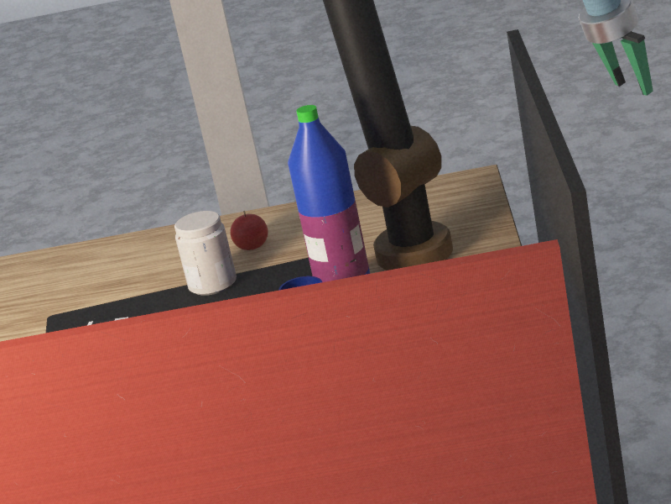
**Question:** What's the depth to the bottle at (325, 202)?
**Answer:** 2.41 meters

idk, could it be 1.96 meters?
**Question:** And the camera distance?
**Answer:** 2.41 meters

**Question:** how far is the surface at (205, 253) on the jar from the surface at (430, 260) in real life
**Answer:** 0.36 meters

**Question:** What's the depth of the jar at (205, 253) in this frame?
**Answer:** 2.57 meters

